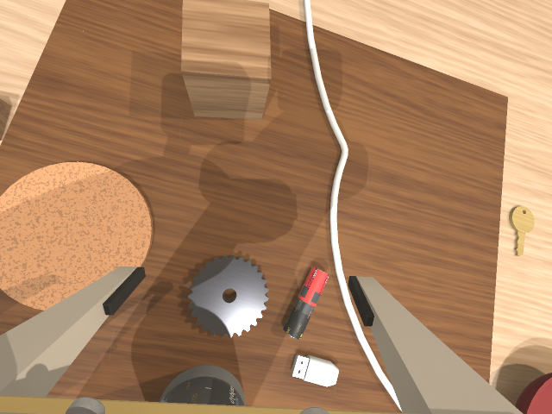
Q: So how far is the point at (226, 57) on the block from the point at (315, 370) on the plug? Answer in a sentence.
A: I'd say 21.7 cm.
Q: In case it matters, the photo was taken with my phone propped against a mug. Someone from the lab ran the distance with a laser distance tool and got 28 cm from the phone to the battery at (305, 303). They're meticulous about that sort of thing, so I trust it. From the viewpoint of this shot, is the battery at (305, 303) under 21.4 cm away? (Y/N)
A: N.
